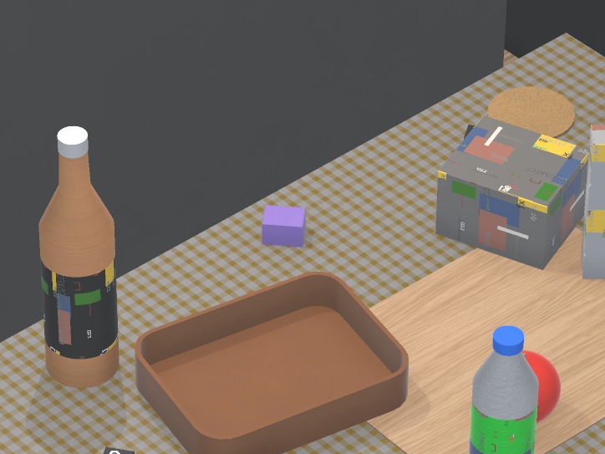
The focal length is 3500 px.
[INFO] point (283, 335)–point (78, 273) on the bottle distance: 0.9 ft
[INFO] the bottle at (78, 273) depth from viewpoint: 11.5 ft
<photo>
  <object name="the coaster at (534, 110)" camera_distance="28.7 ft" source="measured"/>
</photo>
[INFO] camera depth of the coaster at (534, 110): 28.7 ft
